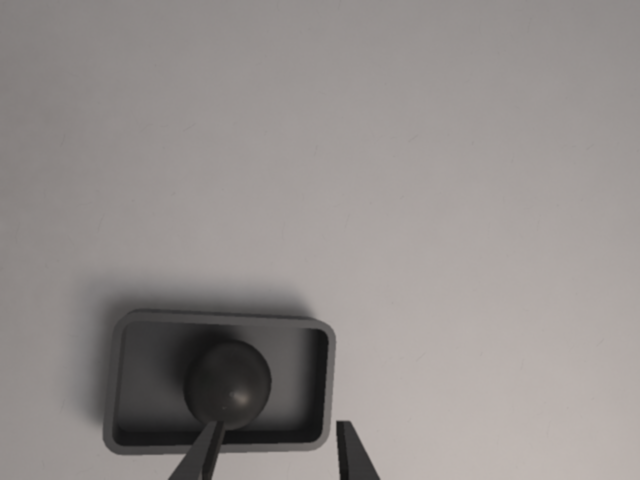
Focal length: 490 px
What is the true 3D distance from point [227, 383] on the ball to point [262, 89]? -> 25 centimeters
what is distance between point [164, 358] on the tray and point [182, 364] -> 1.5 centimeters
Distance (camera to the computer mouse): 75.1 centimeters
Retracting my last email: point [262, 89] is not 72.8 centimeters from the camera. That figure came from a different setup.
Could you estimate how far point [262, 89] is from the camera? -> 43 centimeters
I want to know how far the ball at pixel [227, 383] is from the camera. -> 34.1 centimeters
